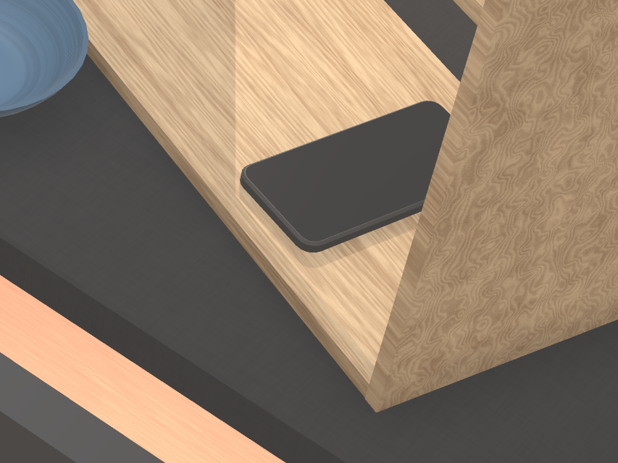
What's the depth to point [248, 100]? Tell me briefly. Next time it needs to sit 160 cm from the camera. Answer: Close to 136.3 cm.
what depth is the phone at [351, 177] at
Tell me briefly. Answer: Estimated at 132 cm.
